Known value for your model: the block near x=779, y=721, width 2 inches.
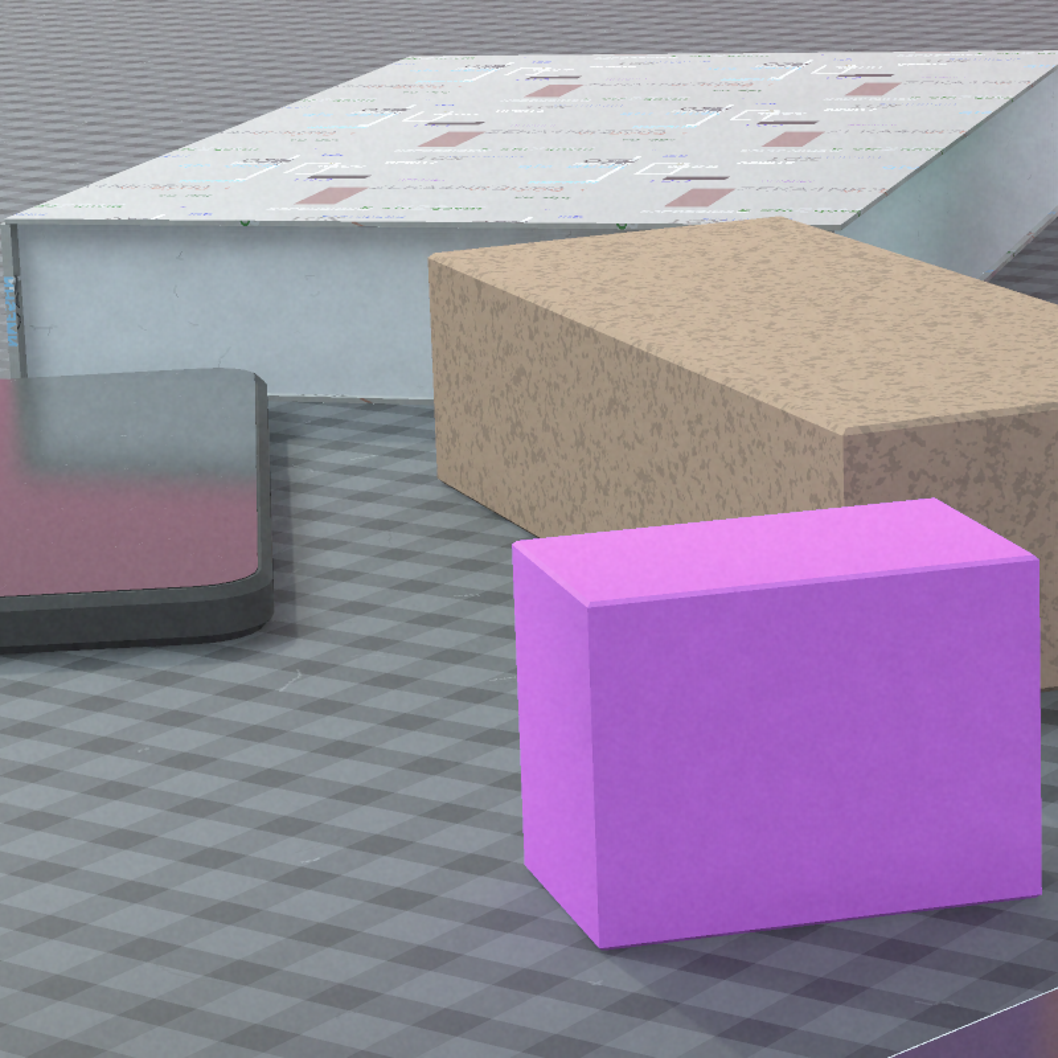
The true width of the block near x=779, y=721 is 2 inches.
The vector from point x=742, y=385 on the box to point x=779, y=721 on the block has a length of 3.7 inches.
